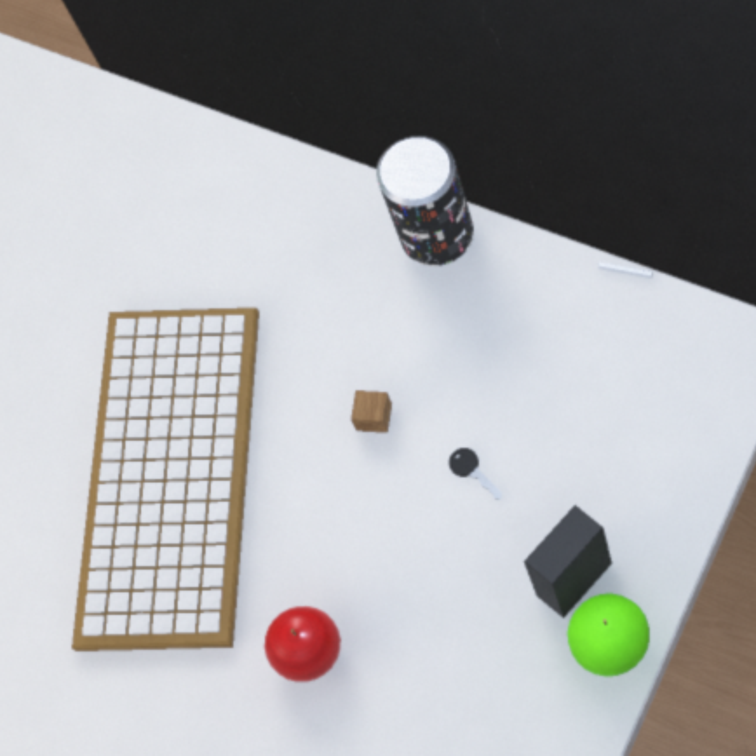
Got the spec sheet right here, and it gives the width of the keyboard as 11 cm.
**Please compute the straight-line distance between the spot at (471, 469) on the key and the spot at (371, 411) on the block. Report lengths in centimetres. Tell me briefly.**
It comes to 8 centimetres.

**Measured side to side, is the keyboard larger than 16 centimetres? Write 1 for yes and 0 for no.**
0

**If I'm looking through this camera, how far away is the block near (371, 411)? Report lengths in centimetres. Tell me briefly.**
The depth is 144 centimetres.

